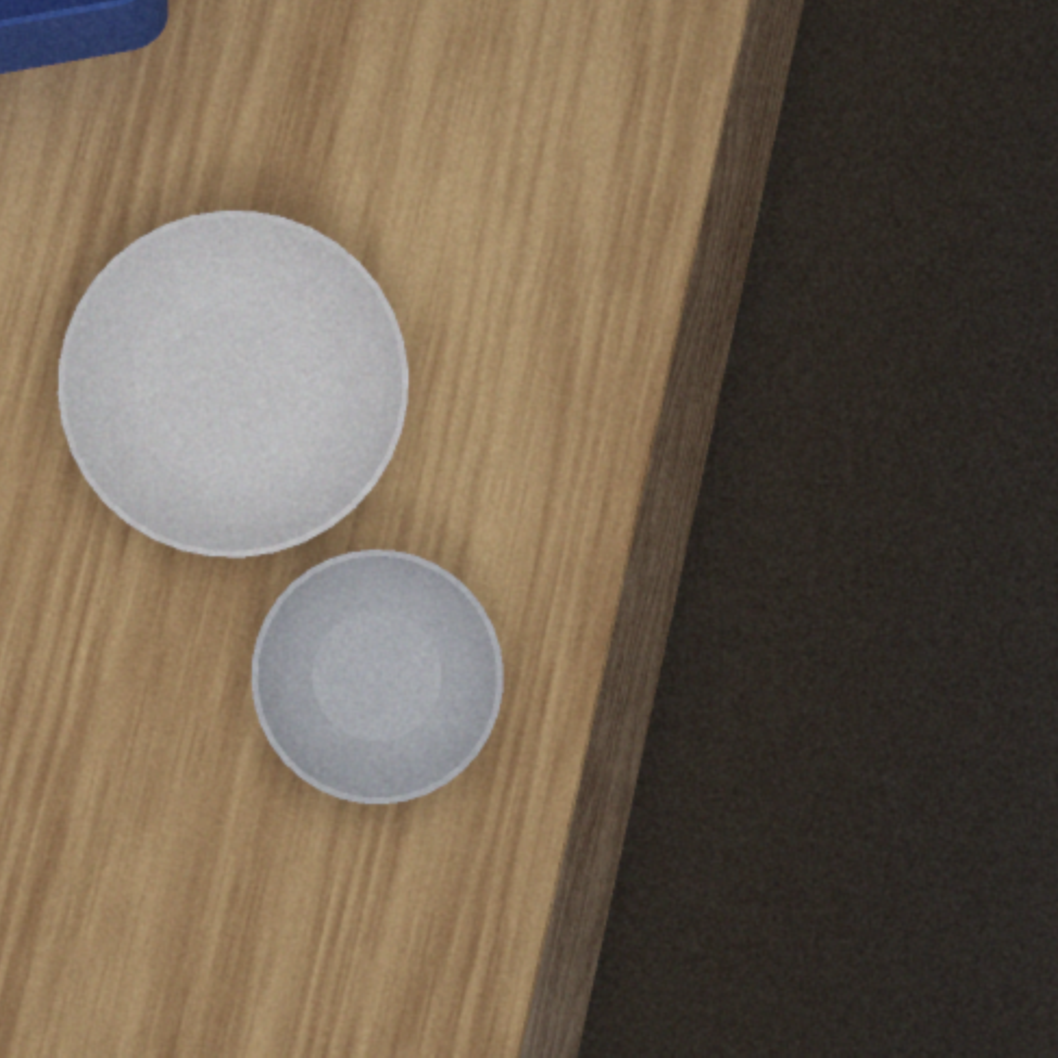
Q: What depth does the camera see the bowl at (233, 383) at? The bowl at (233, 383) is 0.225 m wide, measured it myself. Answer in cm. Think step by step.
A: True size ≈ 22.5 cm (as stated)
Endpoints: (59, 383), (407, 383)
Size in the image = 407 − 59 = 348 px
Focal length ≈ 1930 px
Depth = focal length × true size / size in the image = 1930 × 22.5 / 348 = 124.8 cm
